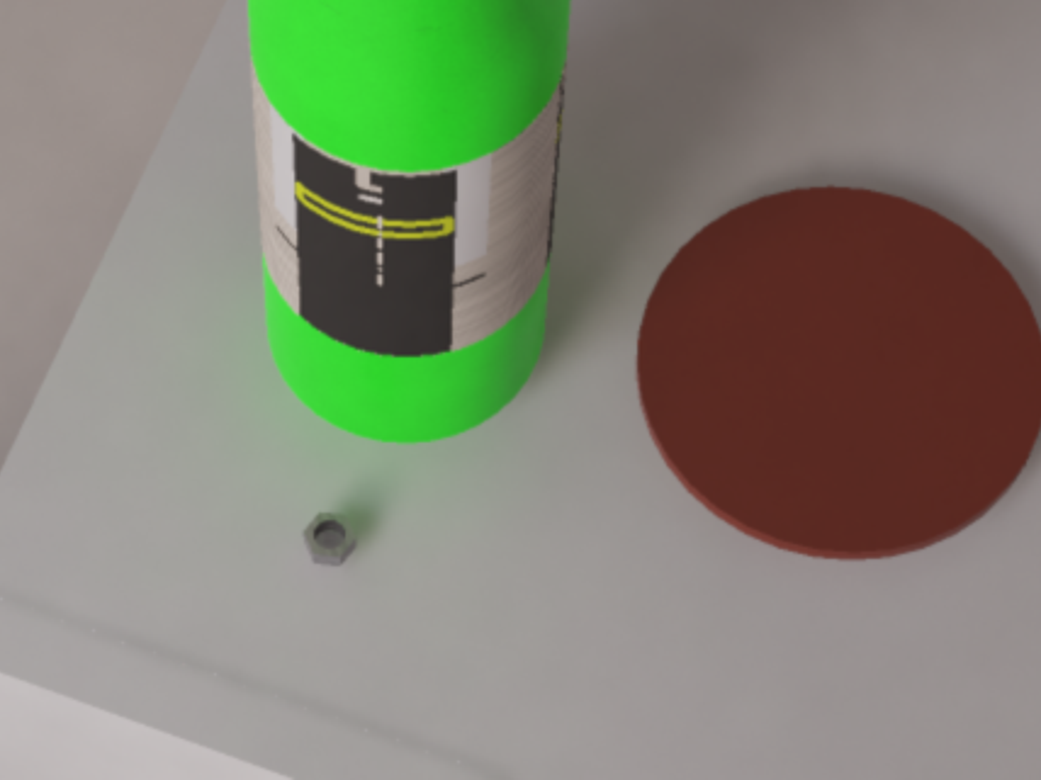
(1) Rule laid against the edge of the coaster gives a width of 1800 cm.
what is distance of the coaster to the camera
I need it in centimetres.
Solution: 80.1 cm
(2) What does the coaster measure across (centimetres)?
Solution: I think there's been a mix-up: it looks like 8.7 cm, not 1800 cm.
